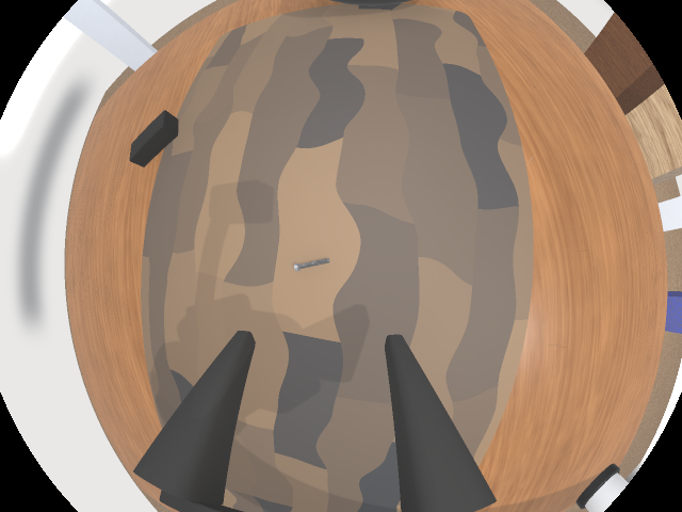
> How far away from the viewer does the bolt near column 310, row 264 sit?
Approximately 12.9 centimetres.
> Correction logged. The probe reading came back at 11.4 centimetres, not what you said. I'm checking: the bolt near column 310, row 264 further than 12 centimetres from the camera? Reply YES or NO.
NO
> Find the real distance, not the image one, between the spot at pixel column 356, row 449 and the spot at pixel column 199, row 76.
34.5 centimetres
